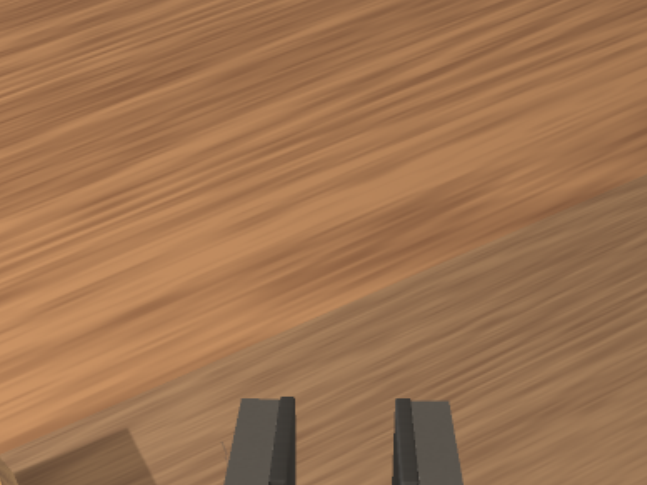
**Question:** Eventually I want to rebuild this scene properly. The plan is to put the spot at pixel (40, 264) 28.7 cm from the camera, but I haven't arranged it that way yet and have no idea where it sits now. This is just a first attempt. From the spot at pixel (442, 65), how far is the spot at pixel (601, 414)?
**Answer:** approximately 15.8 cm

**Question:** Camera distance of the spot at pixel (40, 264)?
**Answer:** approximately 30.9 cm

